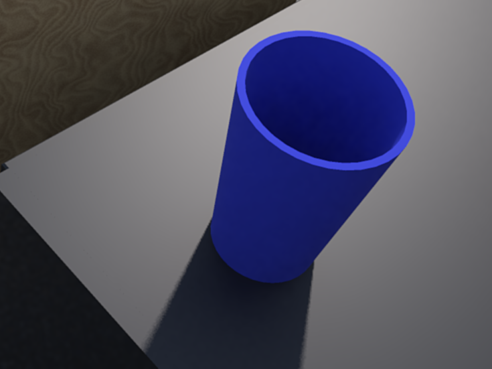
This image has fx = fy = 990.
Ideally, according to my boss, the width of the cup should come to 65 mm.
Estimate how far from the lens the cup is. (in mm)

About 401 mm.

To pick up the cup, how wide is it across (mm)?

About 60 mm.

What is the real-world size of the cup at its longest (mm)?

About 102 mm.

